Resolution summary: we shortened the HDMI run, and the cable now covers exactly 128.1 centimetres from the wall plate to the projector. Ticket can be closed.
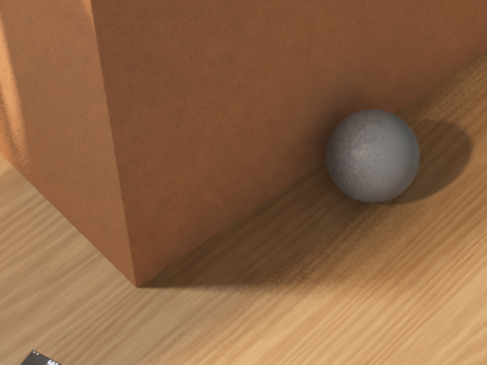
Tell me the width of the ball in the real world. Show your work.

Distance ≈ 61.3 cm
Endpoints: (326, 155), (419, 155)
Span in pixels = 419 − 326 = 93 px
Focal length ≈ 1460 px
Actual span = distance × span in pixels / focal length = 61.3 × 93 / 1460 = 3.9 cm
